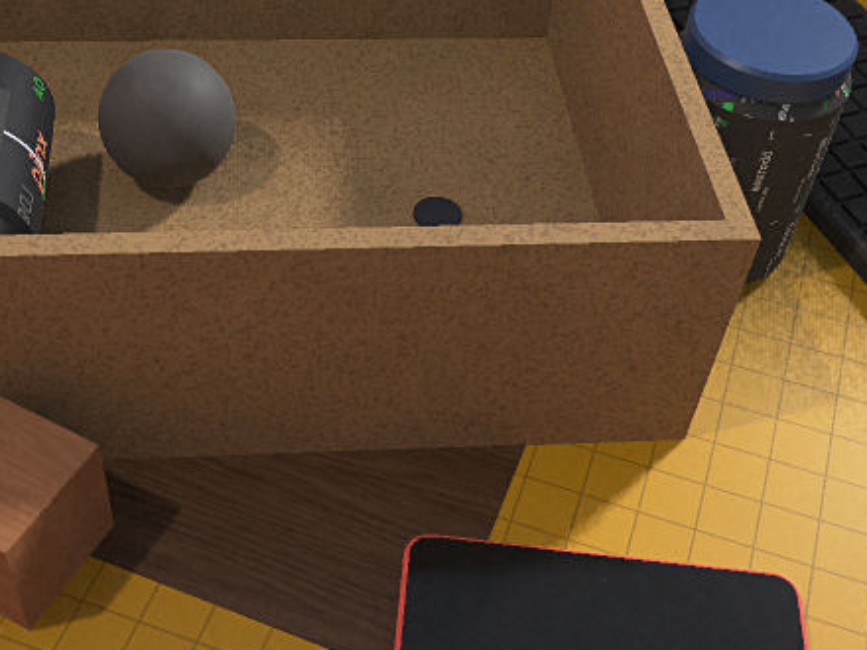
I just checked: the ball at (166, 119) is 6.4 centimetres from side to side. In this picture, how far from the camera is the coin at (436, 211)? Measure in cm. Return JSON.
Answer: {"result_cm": 63.5}
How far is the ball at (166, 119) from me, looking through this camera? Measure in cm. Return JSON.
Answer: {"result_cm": 59.2}
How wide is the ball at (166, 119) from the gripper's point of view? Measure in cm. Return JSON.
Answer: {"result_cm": 6.4}
